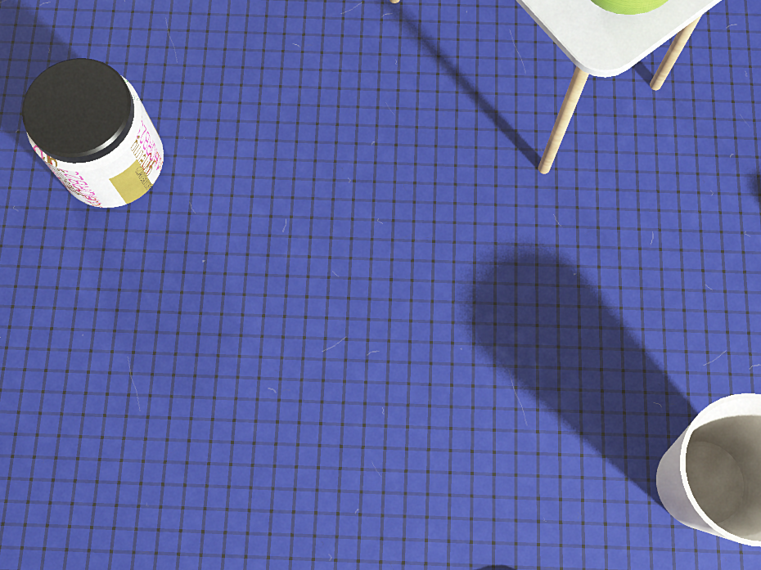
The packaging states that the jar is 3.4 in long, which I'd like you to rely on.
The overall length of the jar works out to 3.4 in.
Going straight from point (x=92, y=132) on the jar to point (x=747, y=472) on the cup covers 15 in.
